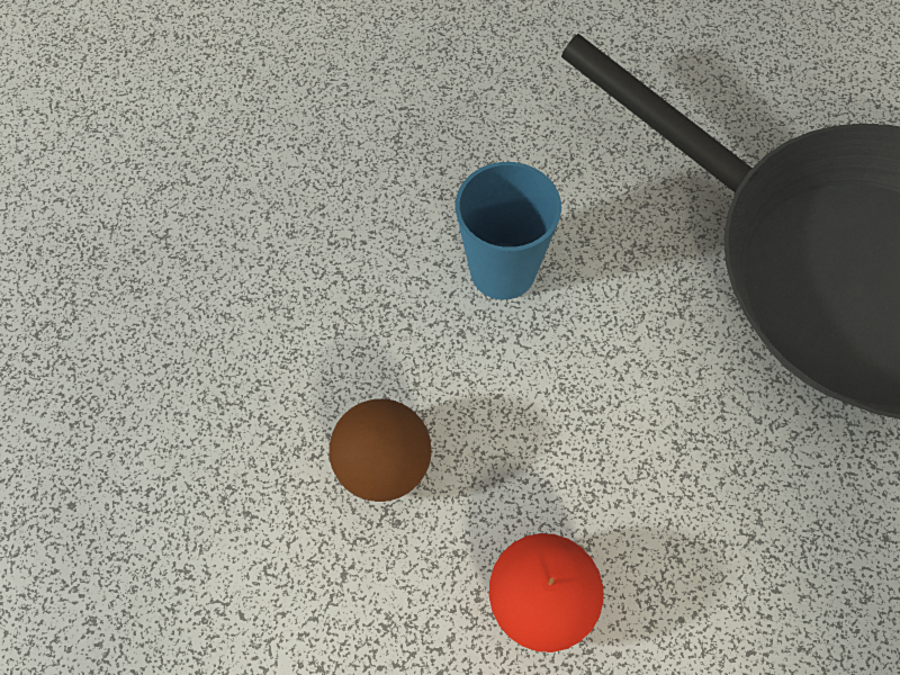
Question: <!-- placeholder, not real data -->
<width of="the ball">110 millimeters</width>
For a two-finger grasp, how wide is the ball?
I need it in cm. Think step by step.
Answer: Depth ≈ 54.1 cm
Edge pixels: (343, 486), (416, 414)
Size in the image = √((416 - 343)² + (486 - 414)²) = 103 px
Focal length ≈ 860 px
Actual size = depth × size in the image / focal length = 54.1 × 103 / 860 = 6.5 cm
